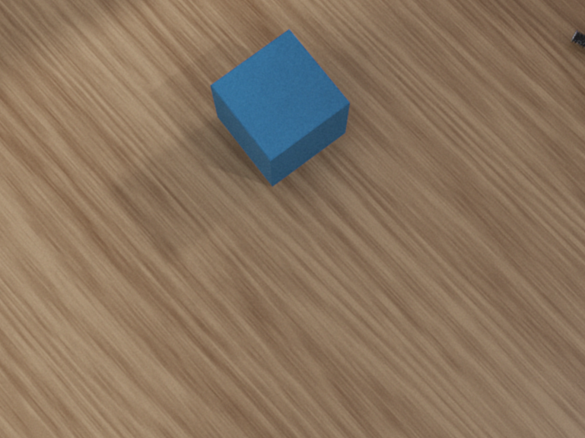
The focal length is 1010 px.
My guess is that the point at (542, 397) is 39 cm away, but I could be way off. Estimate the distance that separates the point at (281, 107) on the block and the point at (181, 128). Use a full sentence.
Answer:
In the real scene, the point at (281, 107) on the block and the point at (181, 128) are separated by 4.6 cm, point to point.
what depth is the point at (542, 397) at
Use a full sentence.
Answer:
The z-distance from the camera to the point at (542, 397) is 31.7 cm.
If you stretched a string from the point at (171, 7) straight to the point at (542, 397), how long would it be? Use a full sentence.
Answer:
In the real scene, the point at (171, 7) and the point at (542, 397) are separated by 17.8 cm, point to point.
